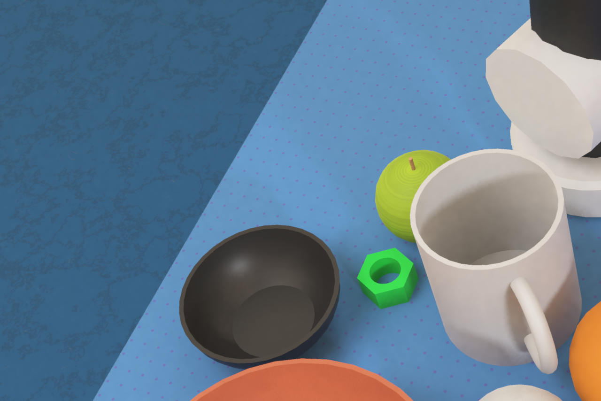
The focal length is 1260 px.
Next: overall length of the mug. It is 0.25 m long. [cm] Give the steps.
Actual size = 25.0 cm (as stated)
No estimate is needed, so the answer is 25.0 cm.
